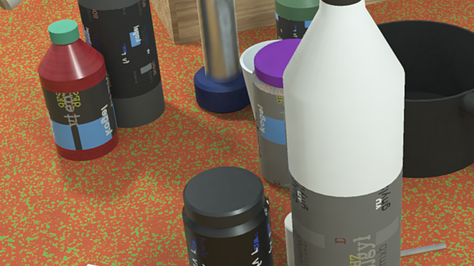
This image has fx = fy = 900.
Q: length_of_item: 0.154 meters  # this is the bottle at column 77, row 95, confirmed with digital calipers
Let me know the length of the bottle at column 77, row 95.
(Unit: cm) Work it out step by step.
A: Physical span ≈ 15.4 cm (as stated)
There's nothing to calculate: the length is 15.4 cm.
